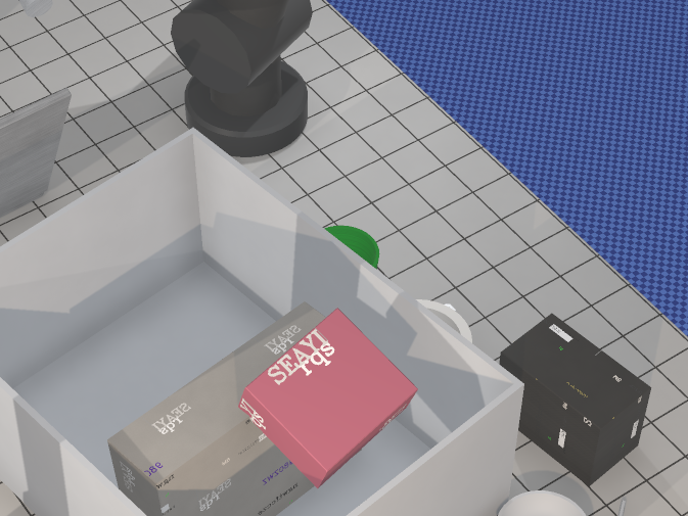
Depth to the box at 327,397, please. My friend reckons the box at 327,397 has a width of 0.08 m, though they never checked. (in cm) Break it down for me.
Physical size: about 10.9 cm
Opposite edges: (276, 445), (376, 348)
Apparent size = sqrt((376 - 276)^2 + (445 - 348)^2) = 139 px
Focal length: about 1730 px
Depth = focal length * physical size / apparent size = 1730 * 10.9 / 139 = 135.7 cm
